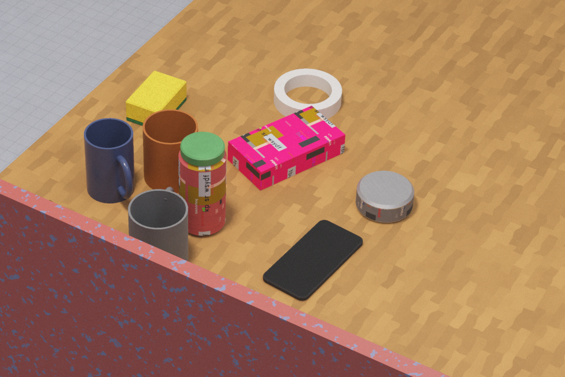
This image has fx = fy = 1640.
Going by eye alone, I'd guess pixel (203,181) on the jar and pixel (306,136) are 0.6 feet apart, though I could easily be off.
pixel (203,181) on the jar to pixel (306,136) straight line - 0.8 feet.
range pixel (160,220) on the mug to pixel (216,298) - 2.1 feet.
